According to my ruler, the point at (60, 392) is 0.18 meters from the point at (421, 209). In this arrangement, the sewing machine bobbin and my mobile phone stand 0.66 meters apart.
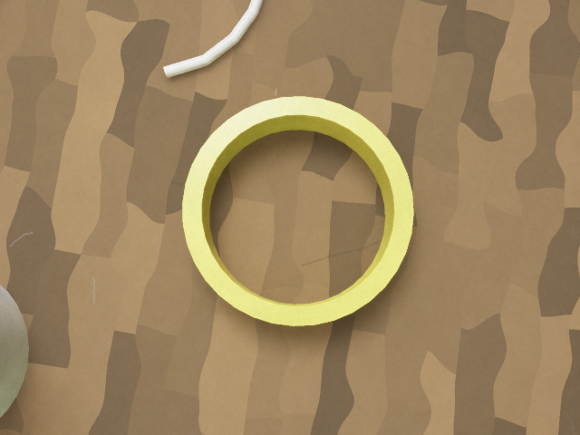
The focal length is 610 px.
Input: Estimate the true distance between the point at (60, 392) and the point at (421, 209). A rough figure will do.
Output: I get 0.18 meters.
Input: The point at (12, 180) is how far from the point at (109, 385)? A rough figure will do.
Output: 0.1 meters
